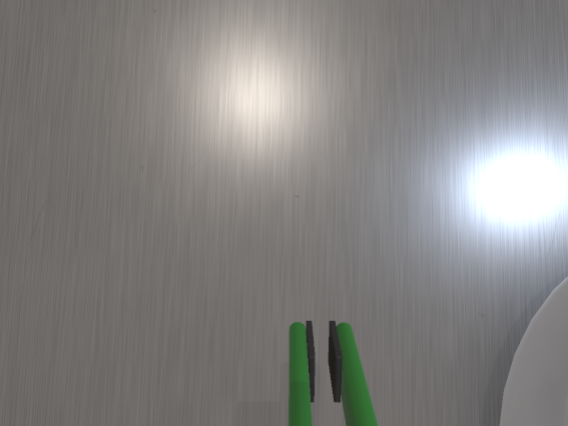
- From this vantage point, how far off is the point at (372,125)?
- About 23.7 centimetres.
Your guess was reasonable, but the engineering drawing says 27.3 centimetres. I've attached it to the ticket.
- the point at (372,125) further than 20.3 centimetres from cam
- Yes.
